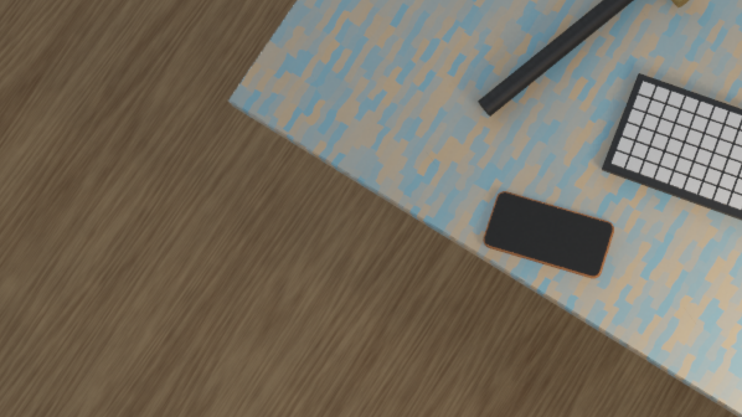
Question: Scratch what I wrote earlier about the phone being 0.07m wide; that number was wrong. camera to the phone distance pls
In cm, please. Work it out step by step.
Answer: Real span ≈ 7.1 cm
Edges: (540, 262), (557, 206)
Apparent span = √((557 - 540)² + (262 - 206)²) = 59 px
Focal length ≈ 1800 px
Distance from the camera = focal length × real span / apparent span = 1800 × 7.1 / 59 = 216.6 cm
